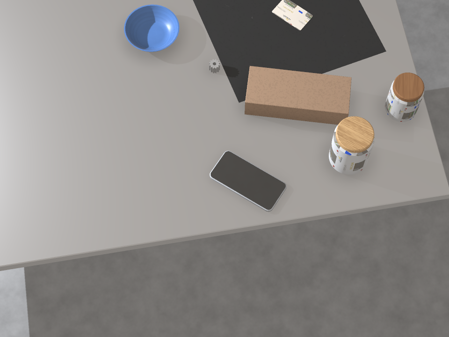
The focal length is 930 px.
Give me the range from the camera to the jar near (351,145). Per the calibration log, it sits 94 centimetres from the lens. 94 centimetres
